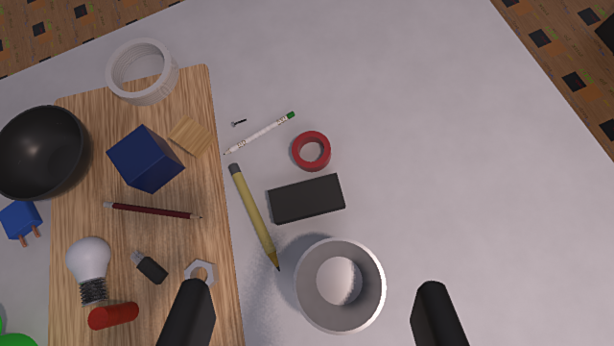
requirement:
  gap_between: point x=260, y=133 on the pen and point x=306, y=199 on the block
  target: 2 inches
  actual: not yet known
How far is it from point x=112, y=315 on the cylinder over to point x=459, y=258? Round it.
15 inches
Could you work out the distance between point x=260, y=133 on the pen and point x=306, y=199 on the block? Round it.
4 inches
